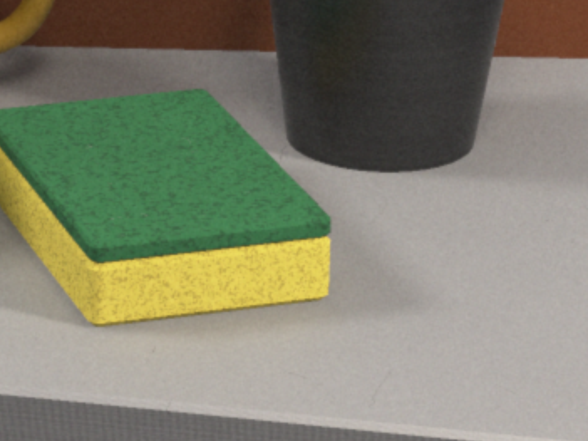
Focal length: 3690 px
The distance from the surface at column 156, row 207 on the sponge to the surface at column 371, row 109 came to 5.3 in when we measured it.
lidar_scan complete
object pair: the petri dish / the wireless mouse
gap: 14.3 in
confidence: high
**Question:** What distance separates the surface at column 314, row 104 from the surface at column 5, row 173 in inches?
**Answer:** 5 in.

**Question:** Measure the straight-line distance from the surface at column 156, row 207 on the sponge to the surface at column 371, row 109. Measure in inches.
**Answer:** 5.3 in.

